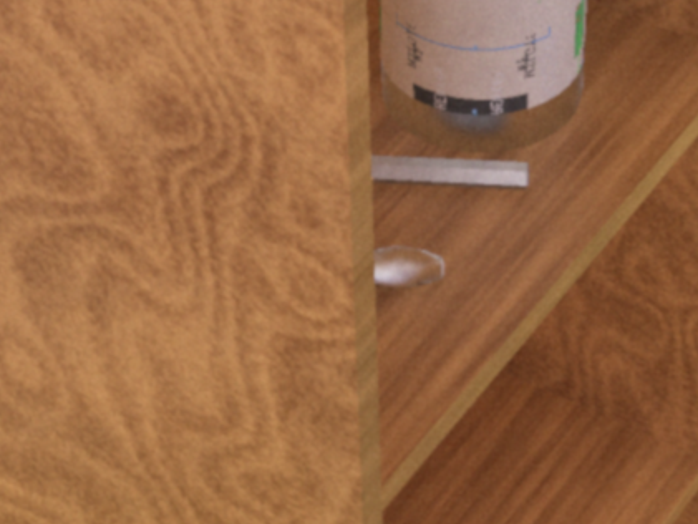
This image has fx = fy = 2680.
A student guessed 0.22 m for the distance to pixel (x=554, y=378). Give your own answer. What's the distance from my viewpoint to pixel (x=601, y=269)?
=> 0.943 m
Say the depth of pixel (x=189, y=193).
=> 0.668 m
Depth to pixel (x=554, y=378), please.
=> 0.994 m
